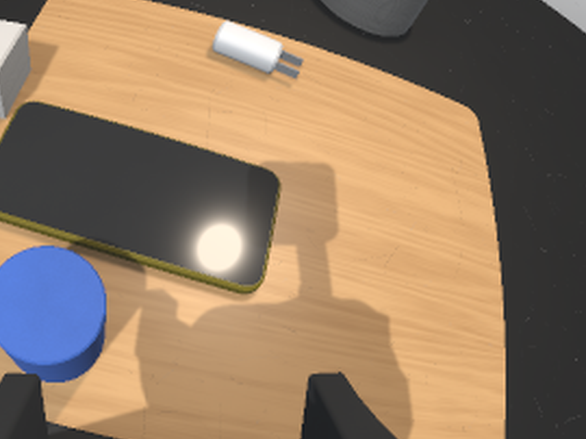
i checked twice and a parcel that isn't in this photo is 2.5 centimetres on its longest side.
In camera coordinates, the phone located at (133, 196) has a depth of 23 centimetres.
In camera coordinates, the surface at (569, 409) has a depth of 28 centimetres.
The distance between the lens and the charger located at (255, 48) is 29 centimetres.
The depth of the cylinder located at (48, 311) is 15 centimetres.
